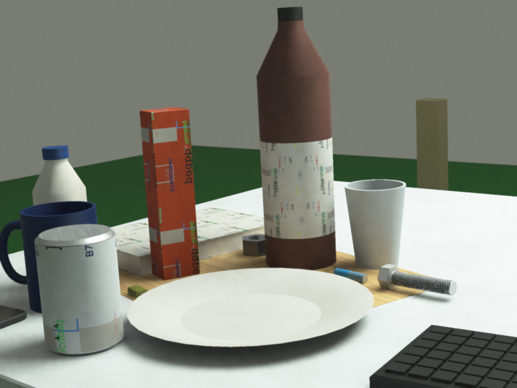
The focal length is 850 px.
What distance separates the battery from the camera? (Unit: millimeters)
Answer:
roughly 962 mm
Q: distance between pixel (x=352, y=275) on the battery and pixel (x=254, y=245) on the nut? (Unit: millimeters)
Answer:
roughly 174 mm
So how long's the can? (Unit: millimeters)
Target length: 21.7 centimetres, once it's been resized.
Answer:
roughly 125 mm
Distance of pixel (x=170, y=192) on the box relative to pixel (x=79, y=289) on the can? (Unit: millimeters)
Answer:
roughly 254 mm
